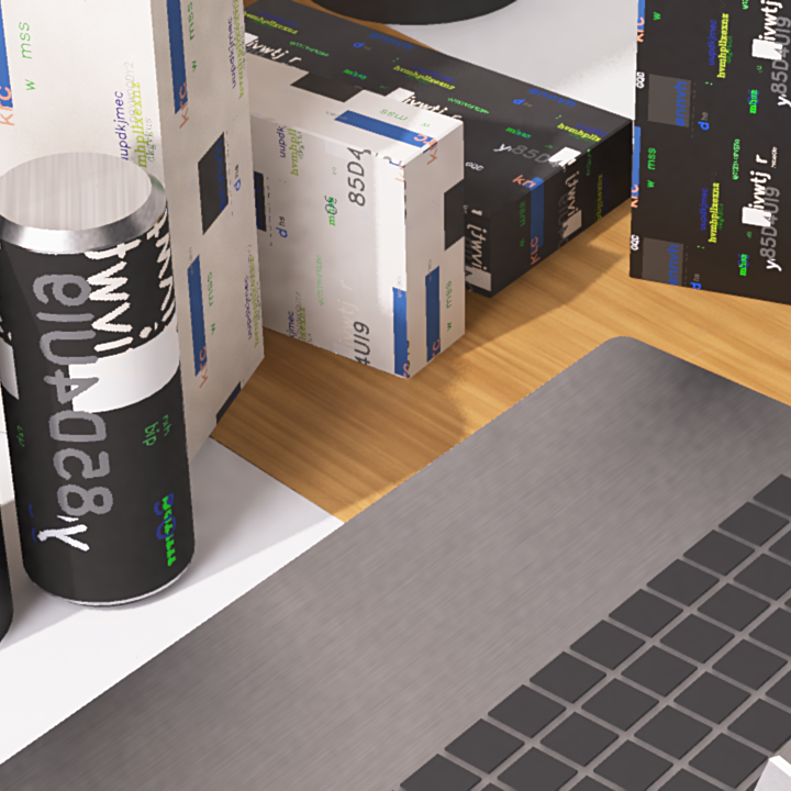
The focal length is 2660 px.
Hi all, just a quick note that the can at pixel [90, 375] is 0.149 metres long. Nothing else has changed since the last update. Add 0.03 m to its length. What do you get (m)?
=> It works out to 0.179 m.
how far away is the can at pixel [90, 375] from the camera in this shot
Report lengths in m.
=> That's 0.814 m.
